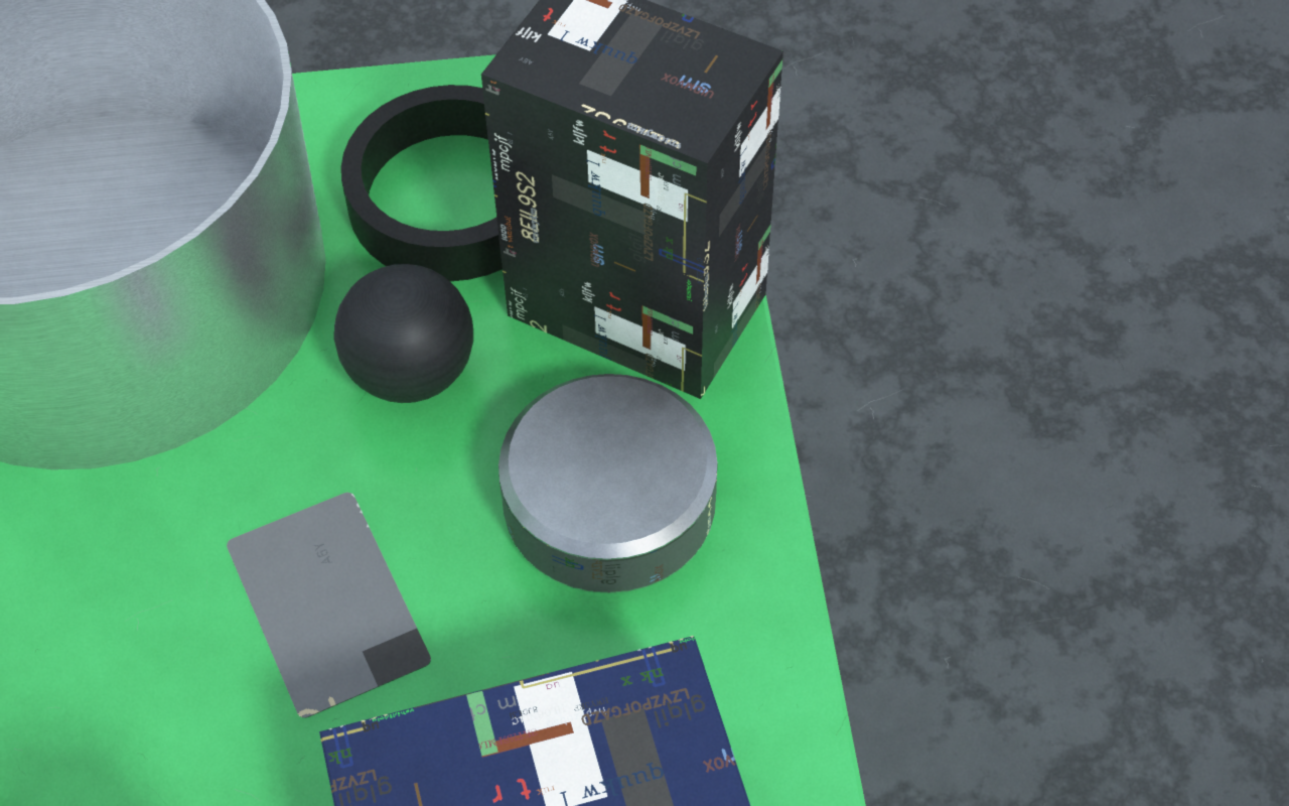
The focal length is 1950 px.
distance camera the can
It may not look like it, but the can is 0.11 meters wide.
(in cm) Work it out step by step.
Actual size = 11.0 cm (from the question)
Edges: (499, 483), (716, 483)
Size in pixels = 716 - 499 = 217 px
Depth = focal length · actual size / size in pixels = 1950 · 11.0 / 217 = 98.8 cm
